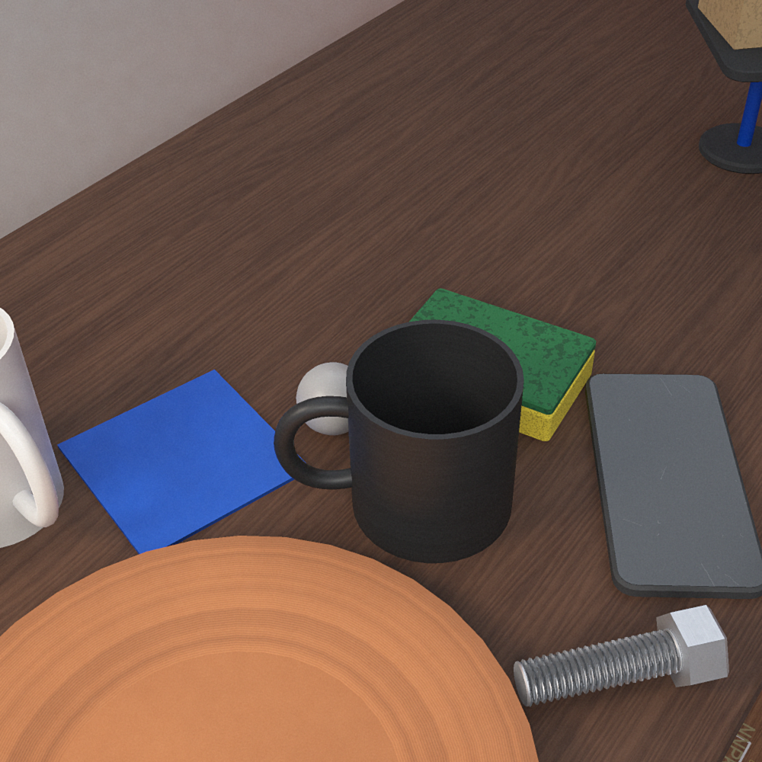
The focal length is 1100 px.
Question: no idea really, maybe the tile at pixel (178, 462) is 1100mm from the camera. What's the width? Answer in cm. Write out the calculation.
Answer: Distance ~ 59.2 cm
Opposite edges: (99, 502), (266, 422)
Size in pixels = sqrt((266 - 99)**2 + (502 - 422)**2) = 185 px
Real size = distance * size in pixels / focal length = 59.2 * 185 / 1100 = 10.0 cm
